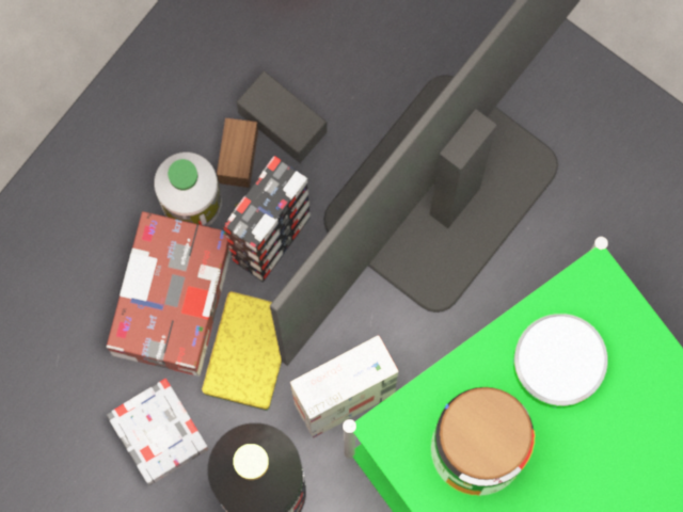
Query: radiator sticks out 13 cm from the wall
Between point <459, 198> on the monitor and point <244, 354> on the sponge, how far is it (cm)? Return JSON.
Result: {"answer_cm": 28}
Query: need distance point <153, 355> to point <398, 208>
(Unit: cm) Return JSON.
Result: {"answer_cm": 33}
